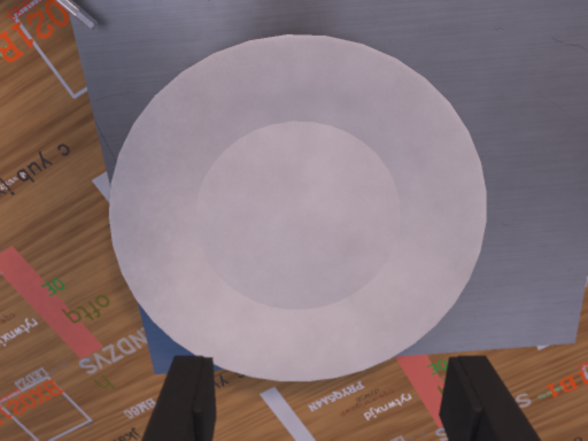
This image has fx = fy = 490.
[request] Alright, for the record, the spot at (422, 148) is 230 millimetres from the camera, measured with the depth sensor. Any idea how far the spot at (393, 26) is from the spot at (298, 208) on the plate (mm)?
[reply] ~95 millimetres.
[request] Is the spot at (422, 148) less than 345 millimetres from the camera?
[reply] Yes.
